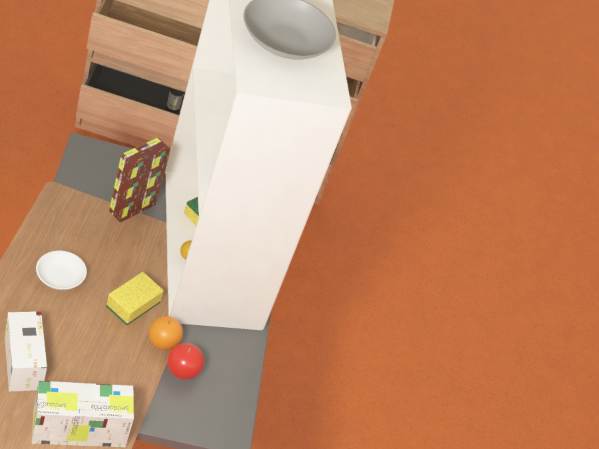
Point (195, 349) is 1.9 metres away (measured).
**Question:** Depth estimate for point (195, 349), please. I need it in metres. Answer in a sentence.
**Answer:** Seen from the camera, point (195, 349) lies at a depth of 1.9 metres.

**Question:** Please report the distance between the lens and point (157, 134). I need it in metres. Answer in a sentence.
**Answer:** Along the camera's viewing axis, point (157, 134) is 3 metres out.

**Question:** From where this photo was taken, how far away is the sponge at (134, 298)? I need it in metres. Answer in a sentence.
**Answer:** The sponge at (134, 298) has a depth from the camera of 2 metres.

